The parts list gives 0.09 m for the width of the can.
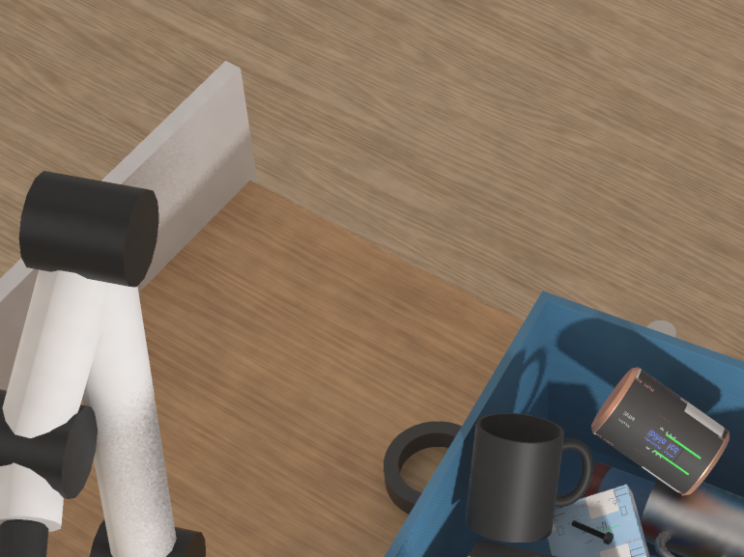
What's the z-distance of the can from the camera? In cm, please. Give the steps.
True size = 9.0 cm (as stated)
Edges: (638, 463), (683, 399)
Size in the image = sqrt((683 - 638)^2 + (463 - 399)^2) = 78 px
Focal length ≈ 2490 px
Depth = focal length * true size / size in the image = 2490 * 9.0 / 78 = 287.3 cm
